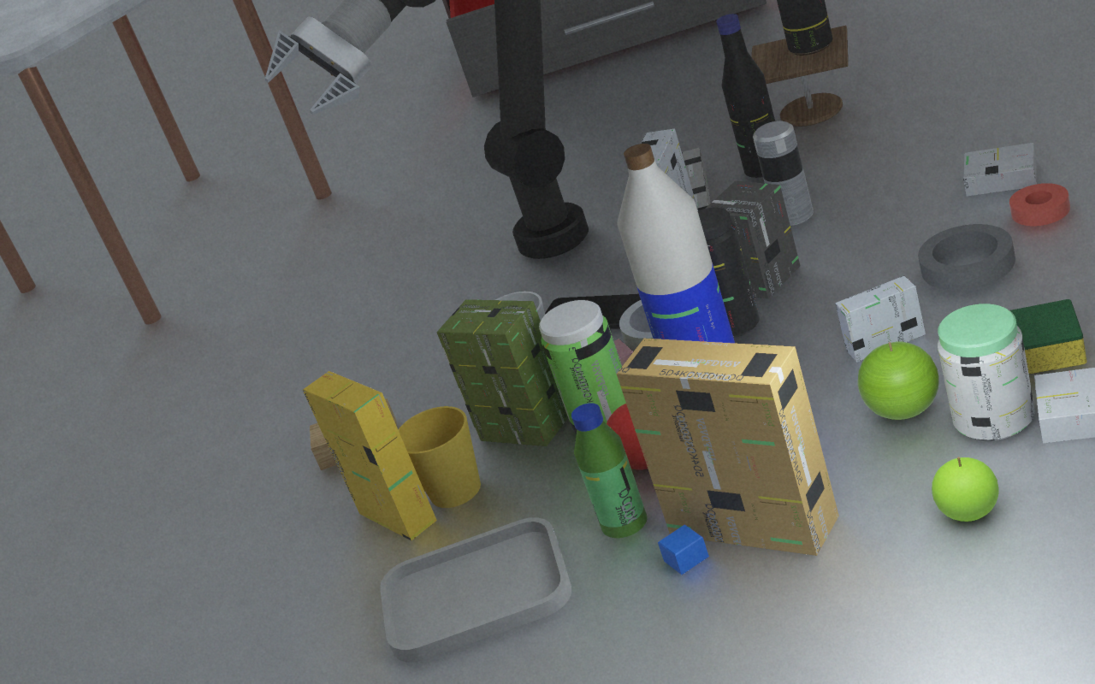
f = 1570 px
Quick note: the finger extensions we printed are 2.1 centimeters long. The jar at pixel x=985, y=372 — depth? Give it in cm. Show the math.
Actual size ≈ 8.1 cm
Edges: (945, 380), (1027, 364)
Apparent size = √((1027 - 945)² + (380 - 364)²) = 84 px
Distance = focal length × actual size / apparent size = 1570 × 8.1 / 84 = 151.4 cm
